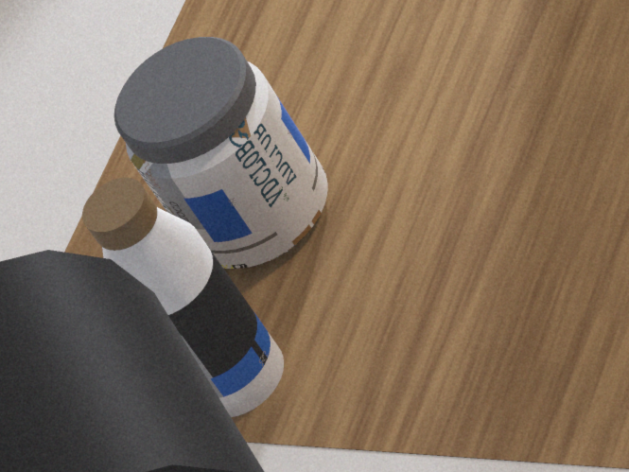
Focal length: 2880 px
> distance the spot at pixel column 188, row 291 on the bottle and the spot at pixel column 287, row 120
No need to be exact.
12 cm
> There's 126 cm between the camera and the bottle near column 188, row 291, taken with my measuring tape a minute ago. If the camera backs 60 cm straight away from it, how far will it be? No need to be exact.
186 cm
